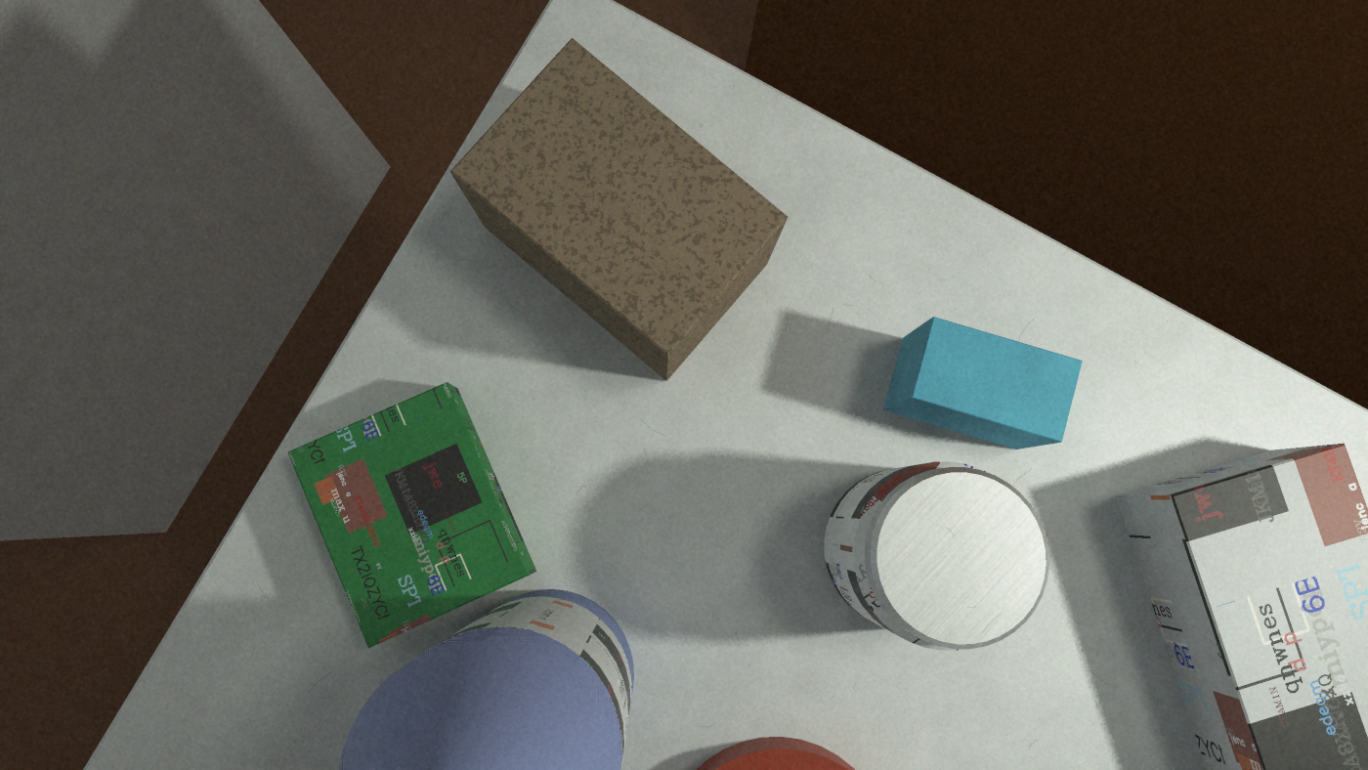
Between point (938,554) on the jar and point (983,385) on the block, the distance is 85 mm.
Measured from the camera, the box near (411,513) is 451 mm away.
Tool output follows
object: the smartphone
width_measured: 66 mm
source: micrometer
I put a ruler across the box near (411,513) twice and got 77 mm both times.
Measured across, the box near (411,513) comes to 77 mm.
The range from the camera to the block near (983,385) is 433 mm.
